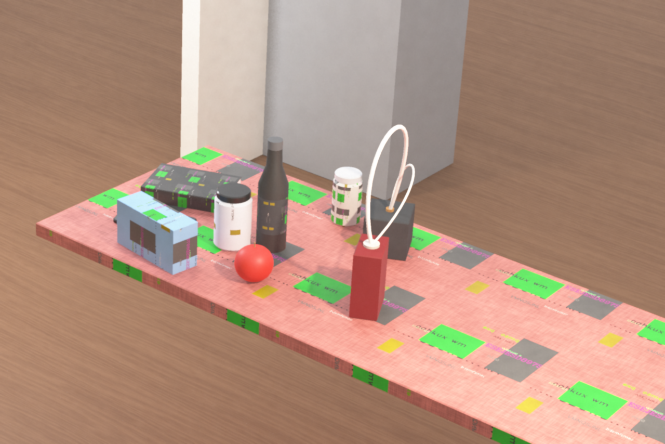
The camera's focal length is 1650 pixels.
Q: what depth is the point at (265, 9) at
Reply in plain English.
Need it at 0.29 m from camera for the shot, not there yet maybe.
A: I'd say 4.9 m.
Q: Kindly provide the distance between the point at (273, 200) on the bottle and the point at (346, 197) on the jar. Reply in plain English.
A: About 0.2 m.
